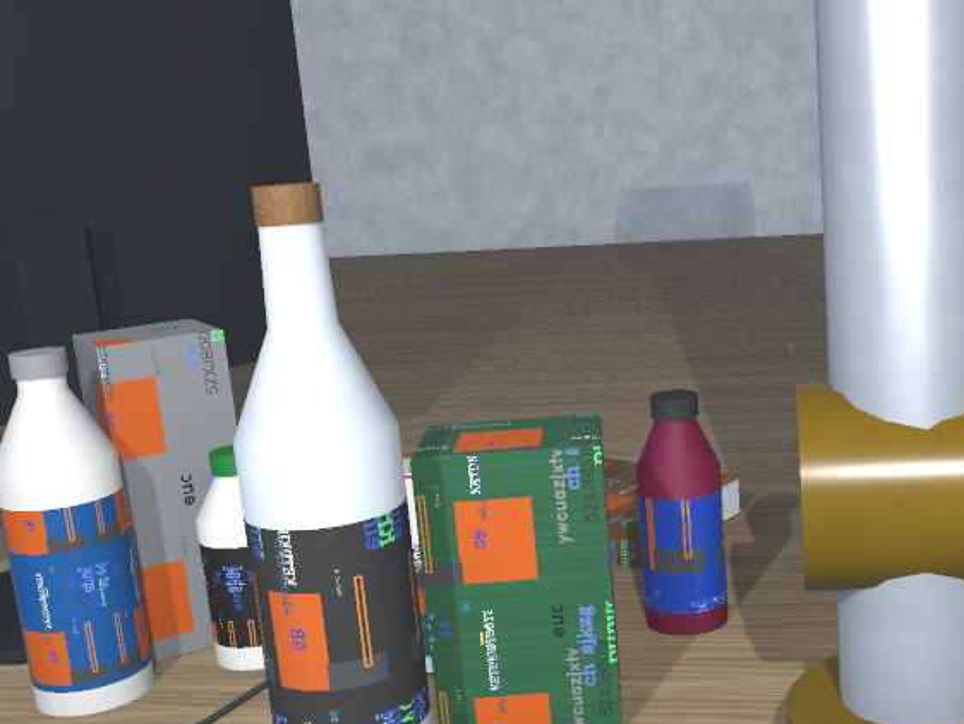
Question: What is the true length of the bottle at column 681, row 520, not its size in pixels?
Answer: around 15.5 cm

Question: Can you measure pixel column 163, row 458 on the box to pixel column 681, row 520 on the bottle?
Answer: around 32.7 cm

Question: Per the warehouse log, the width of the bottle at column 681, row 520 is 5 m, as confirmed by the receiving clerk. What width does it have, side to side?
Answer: It looks closer to 5 cm, so I'd double-check that 5 m.

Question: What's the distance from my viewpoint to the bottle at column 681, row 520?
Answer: around 79.1 cm

